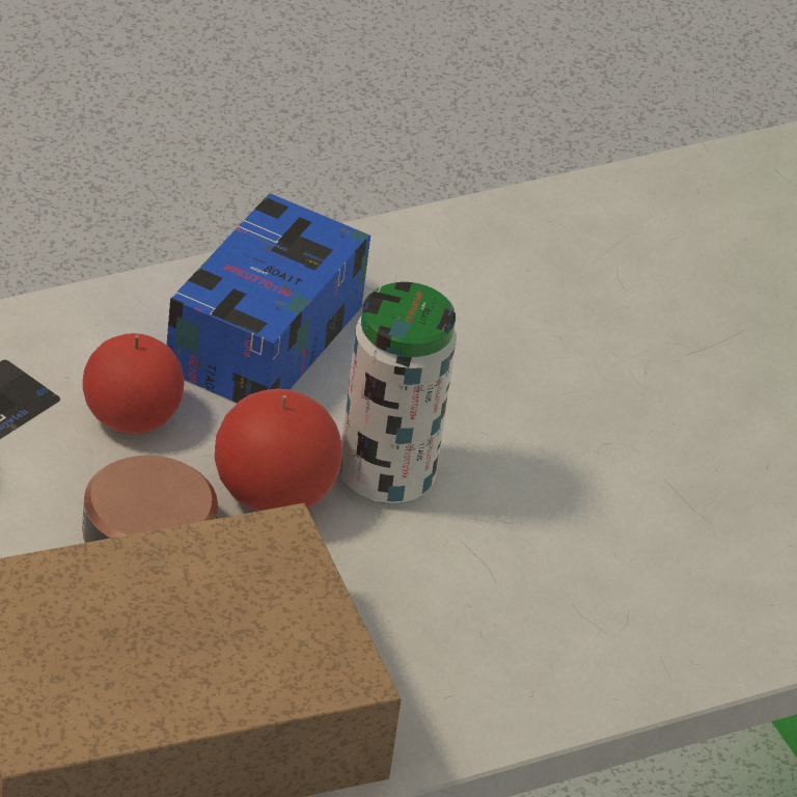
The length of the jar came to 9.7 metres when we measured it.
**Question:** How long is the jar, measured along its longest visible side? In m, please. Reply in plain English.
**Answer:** It looks closer to 0.15 metres, so I'd double-check that 9.7 metres.

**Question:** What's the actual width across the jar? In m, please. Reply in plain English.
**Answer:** 0.06 metres or so.

